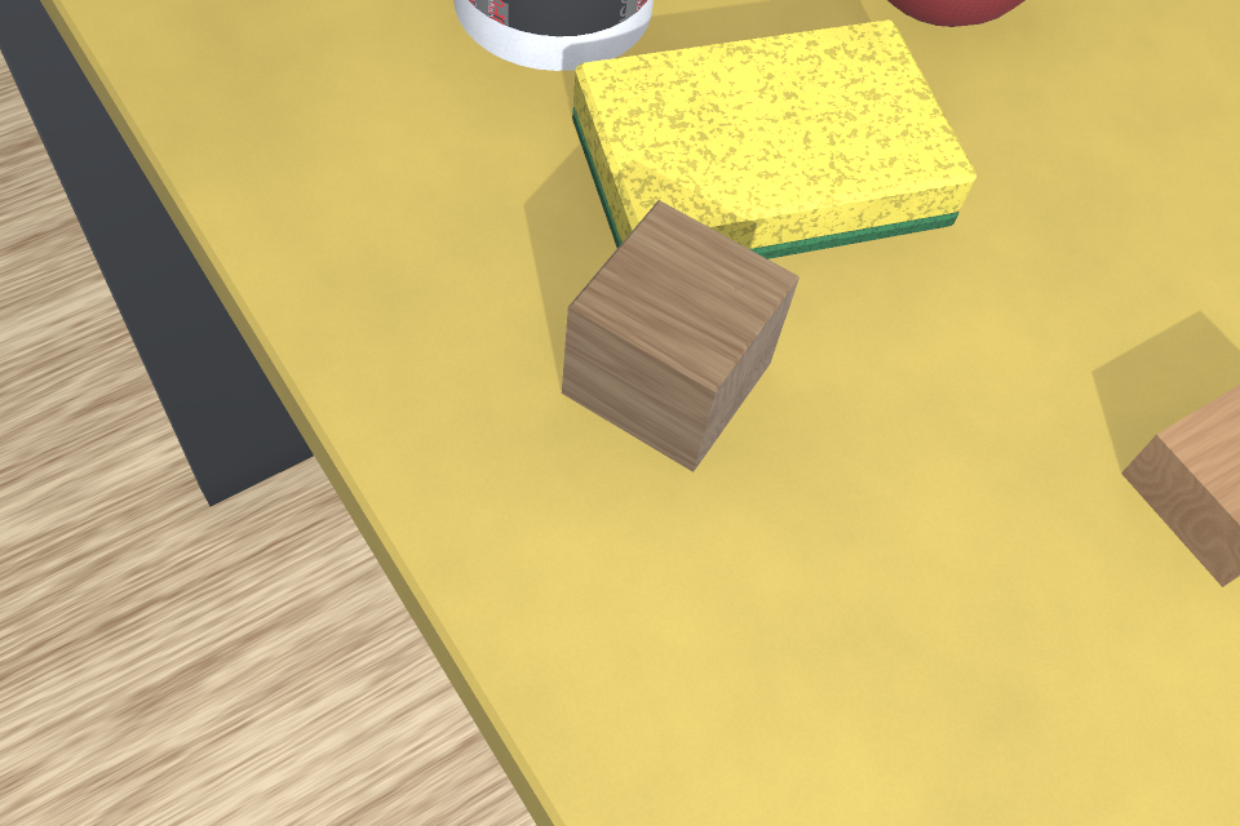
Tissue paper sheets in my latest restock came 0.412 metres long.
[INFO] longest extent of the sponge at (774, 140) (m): 0.111
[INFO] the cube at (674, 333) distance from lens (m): 0.315
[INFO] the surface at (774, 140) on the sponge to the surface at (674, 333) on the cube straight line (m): 0.095
